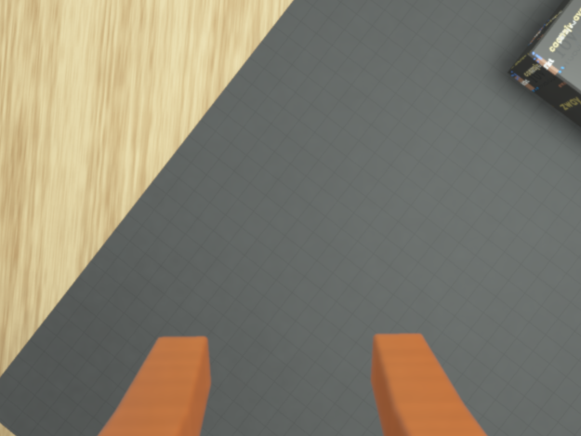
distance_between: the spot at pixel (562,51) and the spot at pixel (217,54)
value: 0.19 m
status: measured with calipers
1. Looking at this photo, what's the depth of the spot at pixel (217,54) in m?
0.308
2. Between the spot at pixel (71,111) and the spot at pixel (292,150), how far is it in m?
0.135
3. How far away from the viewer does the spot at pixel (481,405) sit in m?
0.293
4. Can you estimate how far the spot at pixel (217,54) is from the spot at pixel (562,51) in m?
0.19
